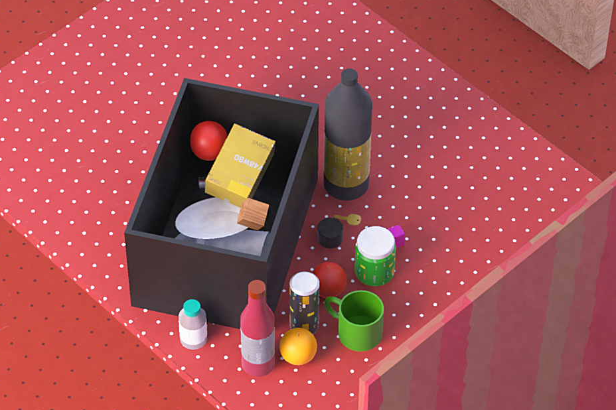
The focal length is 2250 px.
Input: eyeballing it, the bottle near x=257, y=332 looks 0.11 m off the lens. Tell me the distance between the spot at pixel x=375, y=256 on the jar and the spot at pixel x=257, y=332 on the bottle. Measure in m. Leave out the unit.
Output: 0.3
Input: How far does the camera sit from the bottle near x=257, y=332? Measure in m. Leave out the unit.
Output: 3.95
